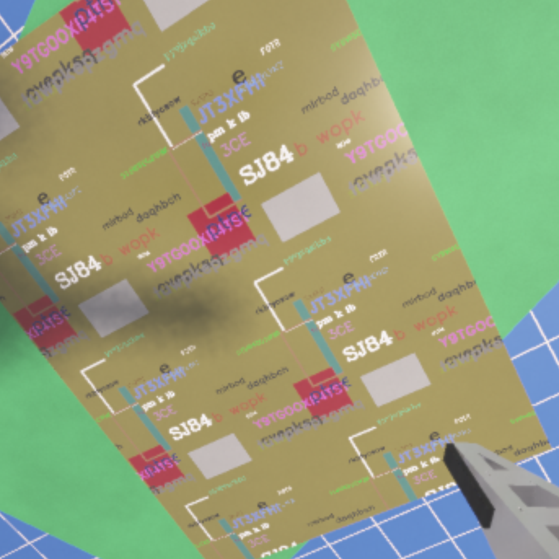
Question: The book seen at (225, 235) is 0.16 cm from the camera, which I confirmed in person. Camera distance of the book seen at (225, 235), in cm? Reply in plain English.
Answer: That 0.16 cm doesn't fit this picture. I'd estimate 16 cm.

